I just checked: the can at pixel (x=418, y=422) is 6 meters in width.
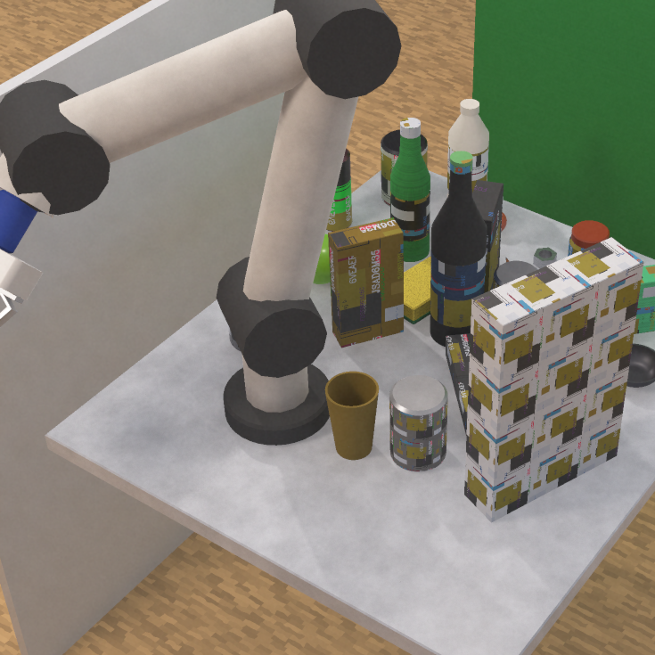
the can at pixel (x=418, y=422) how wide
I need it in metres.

Roughly 0.07 meters. The 6 meters figure must have the wrong number or unit.

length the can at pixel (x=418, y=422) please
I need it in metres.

about 0.12 meters

